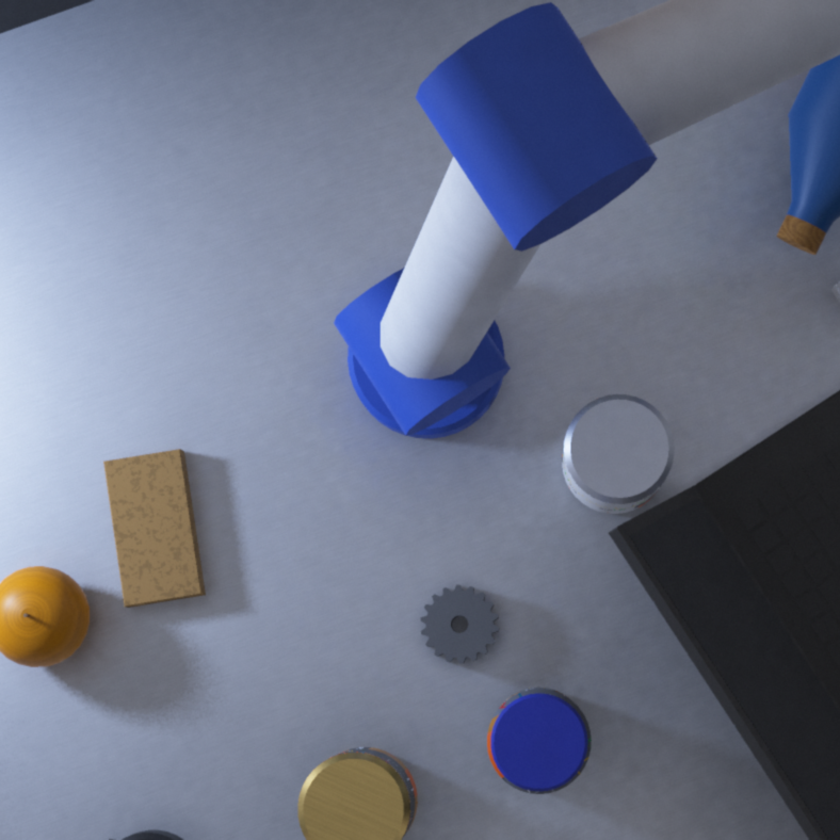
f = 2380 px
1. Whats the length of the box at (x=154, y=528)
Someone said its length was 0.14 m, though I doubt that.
0.1 m
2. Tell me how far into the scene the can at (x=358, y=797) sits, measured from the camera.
1.56 m
